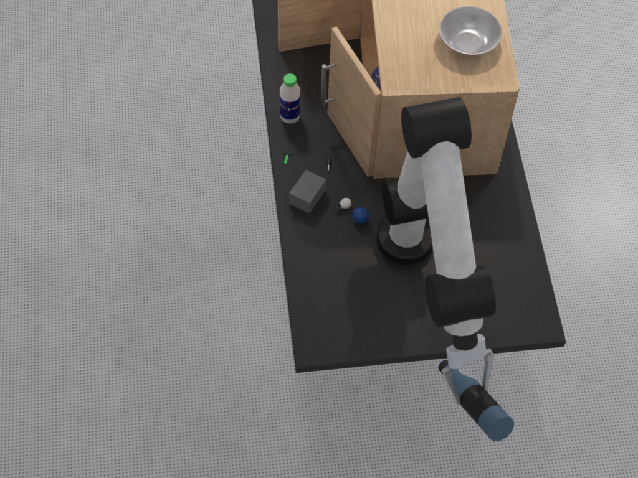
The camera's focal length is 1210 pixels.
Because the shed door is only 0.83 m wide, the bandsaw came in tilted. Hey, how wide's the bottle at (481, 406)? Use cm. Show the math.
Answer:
Depth ≈ 248.0 cm
Opposite edges: (468, 413), (489, 394)
Apparent size = √((489 - 468)² + (413 - 394)²) = 28 px
Actual size = depth · apparent size / focal length = 248.0 · 28 / 1210 = 5.7 cm
